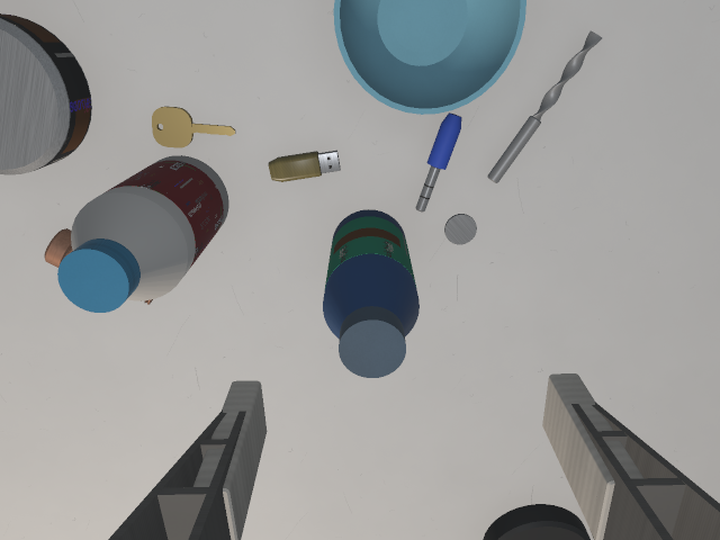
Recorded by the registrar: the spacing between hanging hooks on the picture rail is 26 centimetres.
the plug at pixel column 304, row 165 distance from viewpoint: 33 centimetres
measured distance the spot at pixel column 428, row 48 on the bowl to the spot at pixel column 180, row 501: 27 centimetres
